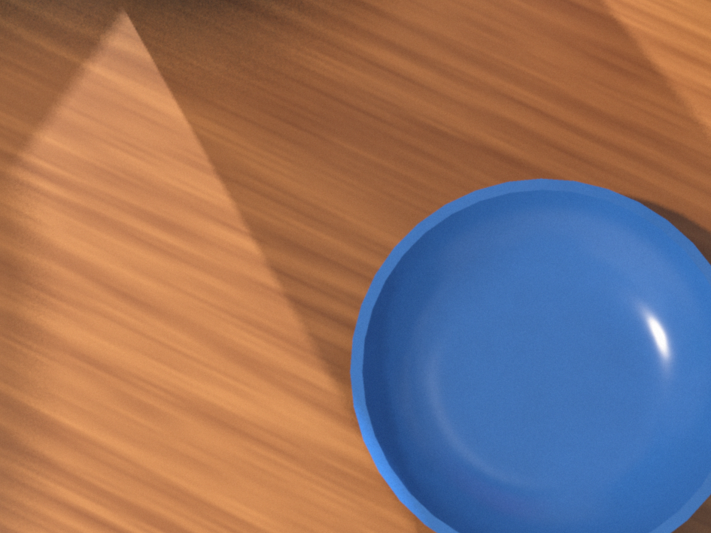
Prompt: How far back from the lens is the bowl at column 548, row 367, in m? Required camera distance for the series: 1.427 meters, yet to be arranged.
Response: 0.428 m

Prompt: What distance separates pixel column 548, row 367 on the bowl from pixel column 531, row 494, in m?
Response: 0.033 m

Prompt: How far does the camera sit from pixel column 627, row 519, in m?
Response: 0.409 m

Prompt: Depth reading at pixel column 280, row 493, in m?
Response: 0.424 m

